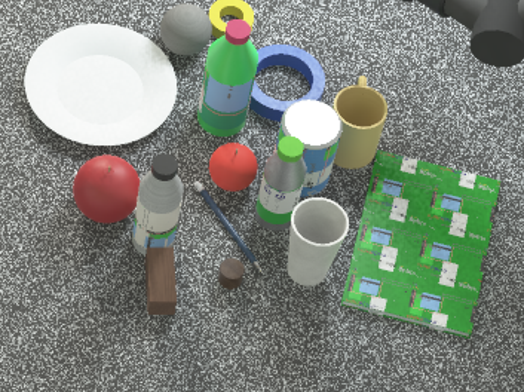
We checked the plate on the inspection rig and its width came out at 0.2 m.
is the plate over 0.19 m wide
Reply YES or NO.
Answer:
YES
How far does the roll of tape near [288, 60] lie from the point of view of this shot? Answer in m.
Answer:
2.79 m
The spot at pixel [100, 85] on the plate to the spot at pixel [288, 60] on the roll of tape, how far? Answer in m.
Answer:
0.26 m
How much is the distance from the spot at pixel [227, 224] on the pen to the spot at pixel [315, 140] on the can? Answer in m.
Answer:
0.16 m
